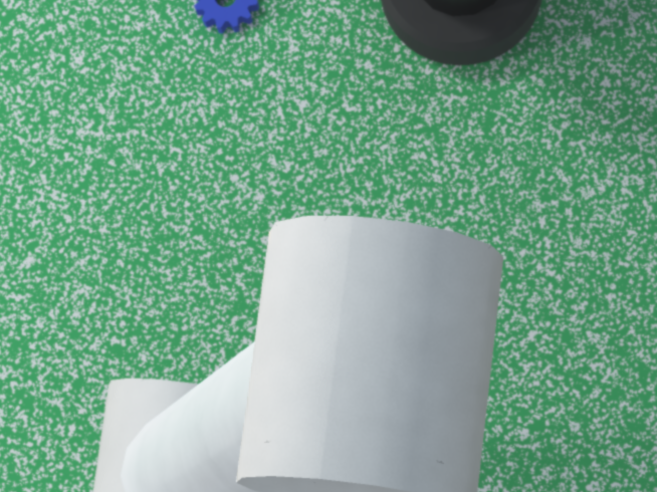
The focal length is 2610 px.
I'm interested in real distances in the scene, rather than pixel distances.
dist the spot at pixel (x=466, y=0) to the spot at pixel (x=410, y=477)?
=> Estimated: 61.5 centimetres.
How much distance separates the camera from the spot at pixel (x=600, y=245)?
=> 144.2 centimetres, roughly.
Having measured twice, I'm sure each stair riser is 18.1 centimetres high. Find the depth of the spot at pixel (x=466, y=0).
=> 141.3 centimetres or so.
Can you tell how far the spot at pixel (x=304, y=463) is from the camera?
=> The camera is 83.6 centimetres from the spot at pixel (x=304, y=463).
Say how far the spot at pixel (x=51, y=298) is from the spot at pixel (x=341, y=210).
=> approx 16.9 centimetres
